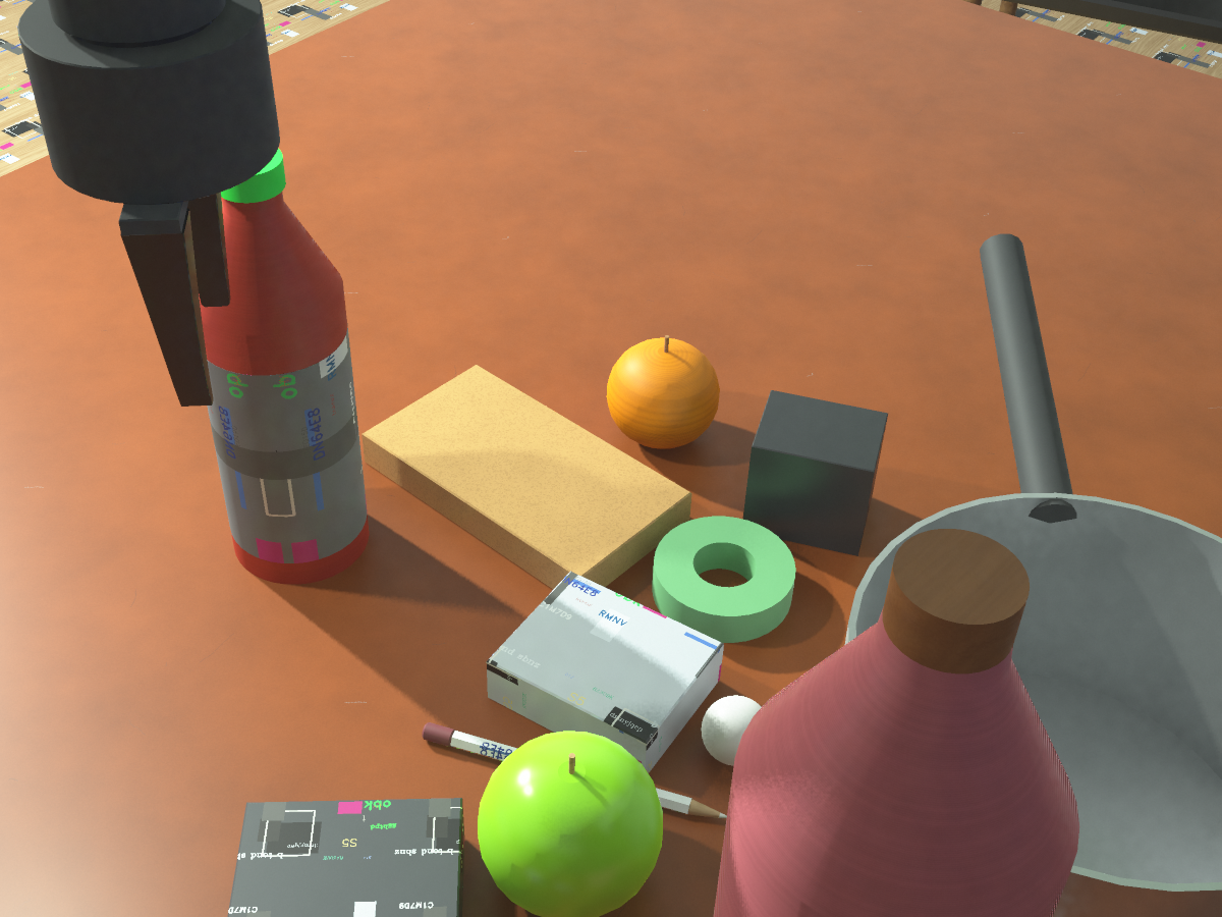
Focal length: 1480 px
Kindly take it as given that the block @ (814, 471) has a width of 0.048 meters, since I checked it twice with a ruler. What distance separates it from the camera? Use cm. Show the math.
True size = 4.8 cm (your figure)
Opposite edges: (750, 460), (874, 484)
Size in pixels = sqrt((874 - 750)^2 + (484 - 460)^2) = 126 px
Depth = focal length * true size / size in pixels = 1480 * 4.8 / 126 = 56.4 cm
